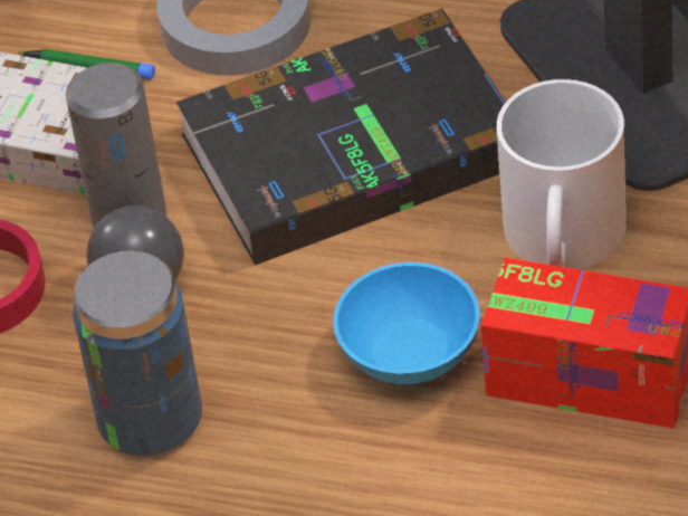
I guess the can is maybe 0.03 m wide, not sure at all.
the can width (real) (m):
0.05
